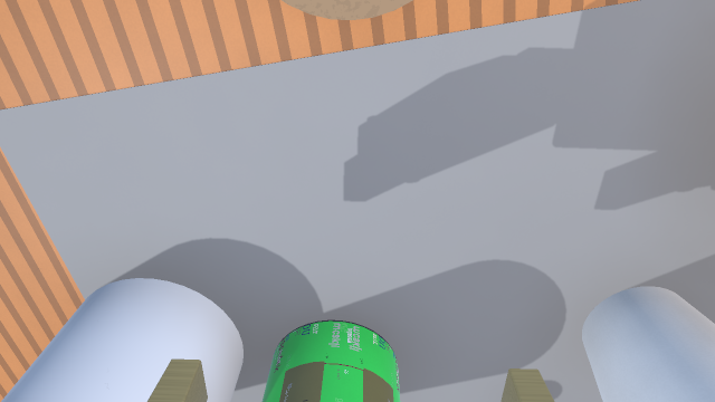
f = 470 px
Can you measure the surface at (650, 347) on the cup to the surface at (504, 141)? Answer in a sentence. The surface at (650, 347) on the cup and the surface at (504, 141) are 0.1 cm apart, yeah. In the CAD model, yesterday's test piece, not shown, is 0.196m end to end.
I think there's been a mix-up: it looks like 0.102m, not 0.1 cm.

